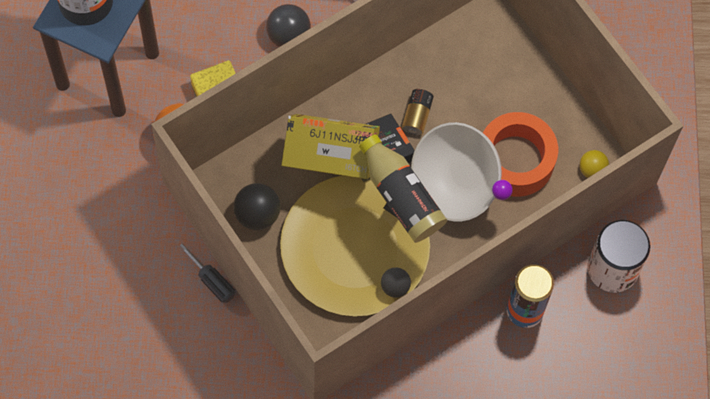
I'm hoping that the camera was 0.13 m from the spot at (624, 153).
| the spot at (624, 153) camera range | 2.89 m |
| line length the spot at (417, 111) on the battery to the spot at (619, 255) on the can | 0.37 m |
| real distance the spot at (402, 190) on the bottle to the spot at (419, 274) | 0.17 m |
